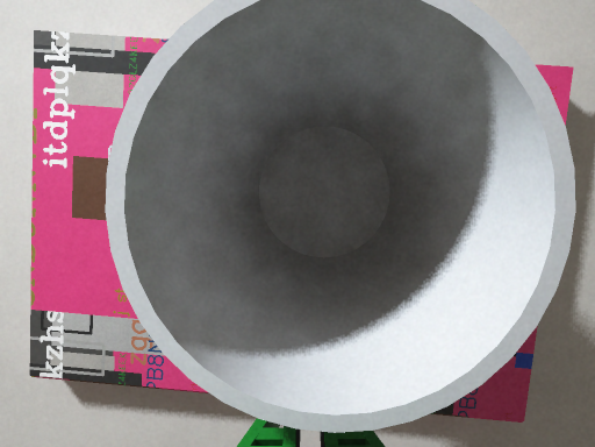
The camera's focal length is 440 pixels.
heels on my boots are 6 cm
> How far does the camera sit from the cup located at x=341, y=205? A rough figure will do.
15 cm, roughly.
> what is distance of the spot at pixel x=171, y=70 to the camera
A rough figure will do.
The depth is 7 cm.
